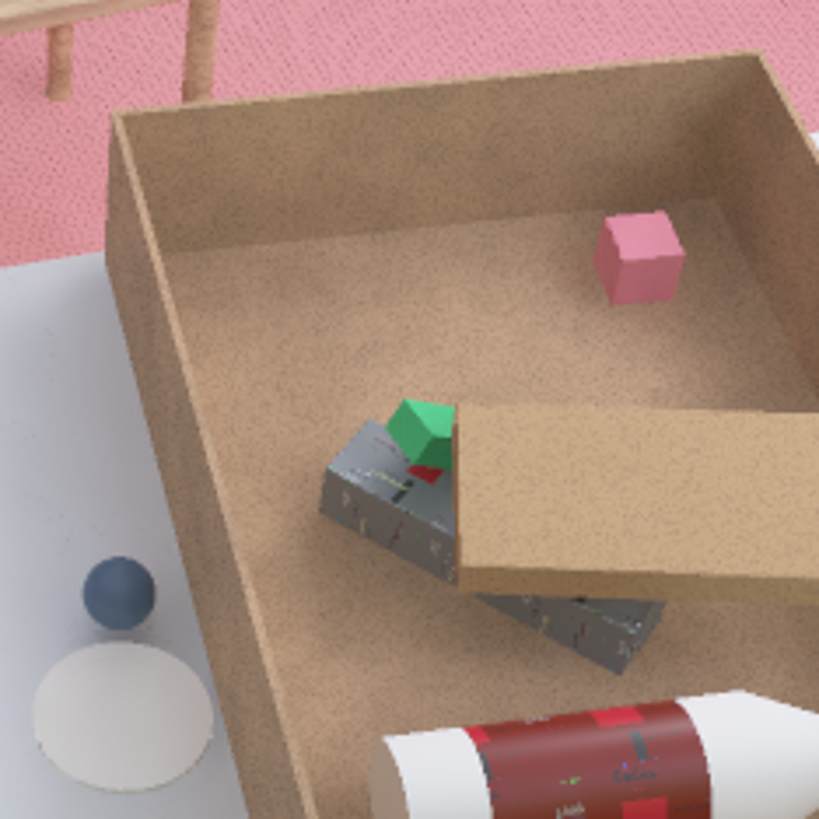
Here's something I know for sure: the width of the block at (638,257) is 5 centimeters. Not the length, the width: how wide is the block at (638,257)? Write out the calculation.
Real size = 5.0 cm (your figure)
No estimate is needed, so the answer is 5.0 cm.
